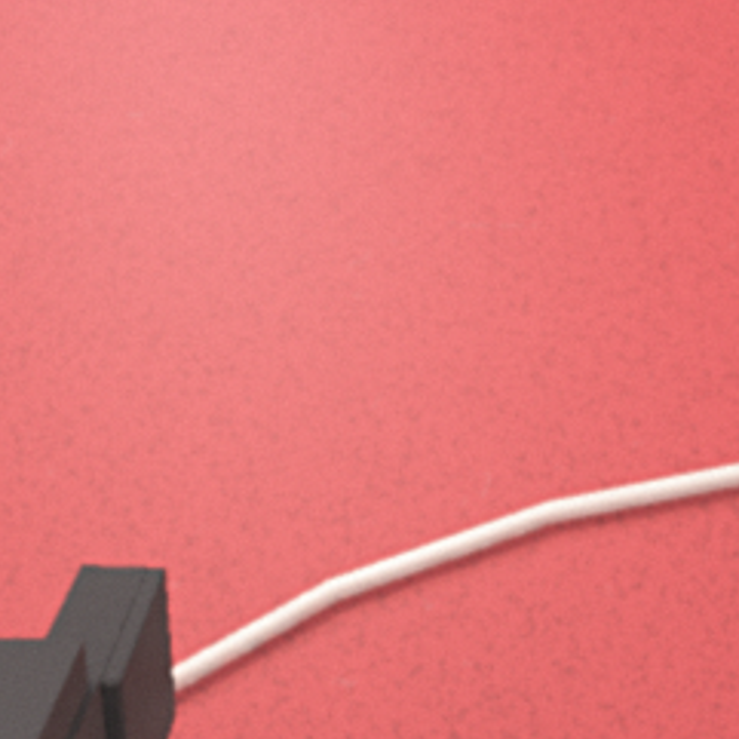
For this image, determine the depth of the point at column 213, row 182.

I'd estimate 39 cm.

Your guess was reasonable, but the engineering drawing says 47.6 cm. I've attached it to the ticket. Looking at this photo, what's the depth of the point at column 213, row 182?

47.6 cm from the camera.

